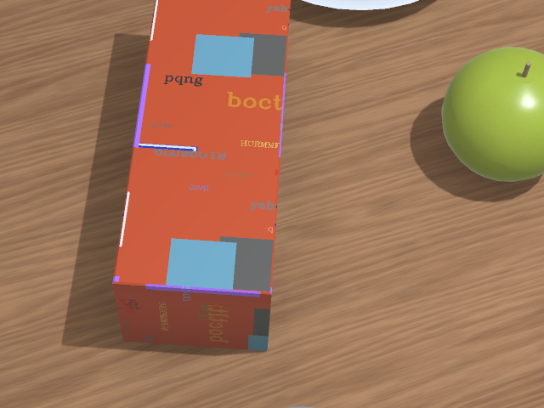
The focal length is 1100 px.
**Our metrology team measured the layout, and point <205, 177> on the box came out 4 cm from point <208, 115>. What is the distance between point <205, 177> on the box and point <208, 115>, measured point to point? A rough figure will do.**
4 cm

